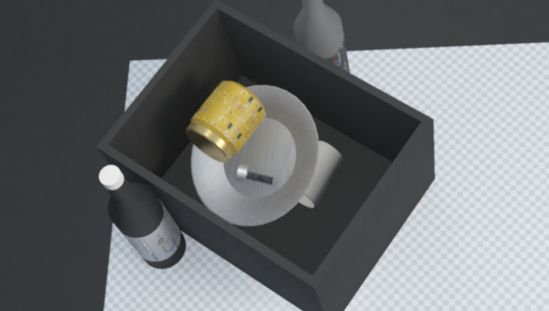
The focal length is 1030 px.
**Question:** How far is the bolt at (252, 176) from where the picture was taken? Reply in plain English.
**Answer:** The range from the camera to the bolt at (252, 176) is 158 cm.

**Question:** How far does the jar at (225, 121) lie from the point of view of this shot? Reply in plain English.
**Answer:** Along the camera's viewing axis, the jar at (225, 121) is 154 cm out.

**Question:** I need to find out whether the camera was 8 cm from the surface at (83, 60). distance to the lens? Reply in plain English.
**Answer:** The surface at (83, 60) has a depth from the camera of 272 cm.

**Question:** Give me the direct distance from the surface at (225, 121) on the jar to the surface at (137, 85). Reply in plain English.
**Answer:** A straight line from the surface at (225, 121) on the jar to the surface at (137, 85) would be 34 cm long.

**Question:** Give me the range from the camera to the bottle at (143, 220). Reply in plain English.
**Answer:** The bottle at (143, 220) is at a depth of 150 cm.

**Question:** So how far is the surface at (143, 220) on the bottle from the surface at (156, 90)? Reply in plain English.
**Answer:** The straight-line distance between the surface at (143, 220) on the bottle and the surface at (156, 90) is 21 cm.

